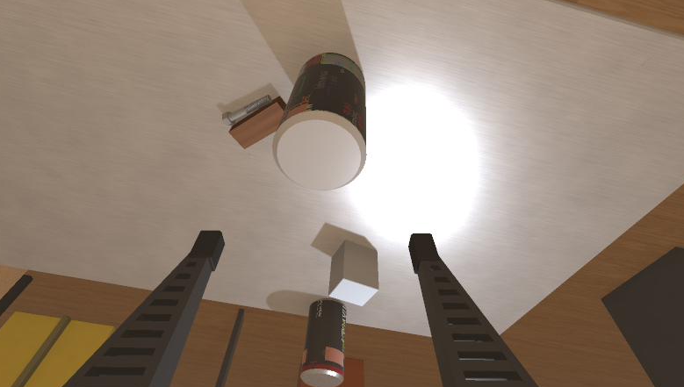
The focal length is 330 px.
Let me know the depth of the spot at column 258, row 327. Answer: about 2337 millimeters
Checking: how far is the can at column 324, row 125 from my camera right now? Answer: about 207 millimeters
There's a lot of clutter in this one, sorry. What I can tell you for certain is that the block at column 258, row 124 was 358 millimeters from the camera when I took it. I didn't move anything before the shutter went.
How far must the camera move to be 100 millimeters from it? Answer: 258 millimeters
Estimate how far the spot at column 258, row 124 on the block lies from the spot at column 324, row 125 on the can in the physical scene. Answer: about 158 millimeters
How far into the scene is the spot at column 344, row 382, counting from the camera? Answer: about 2646 millimeters
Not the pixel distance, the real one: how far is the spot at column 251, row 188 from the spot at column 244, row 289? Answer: about 255 millimeters
